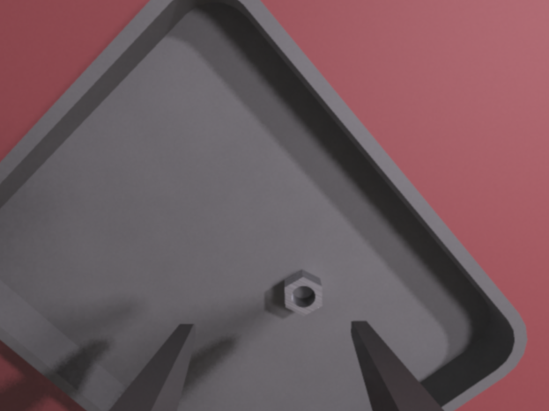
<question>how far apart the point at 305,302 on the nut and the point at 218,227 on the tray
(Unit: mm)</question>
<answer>51 millimeters</answer>
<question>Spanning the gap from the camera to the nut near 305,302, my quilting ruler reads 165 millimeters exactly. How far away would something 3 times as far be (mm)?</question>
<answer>495 millimeters</answer>
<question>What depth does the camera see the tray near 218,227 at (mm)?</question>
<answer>161 millimeters</answer>
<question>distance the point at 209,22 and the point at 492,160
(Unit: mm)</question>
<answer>128 millimeters</answer>
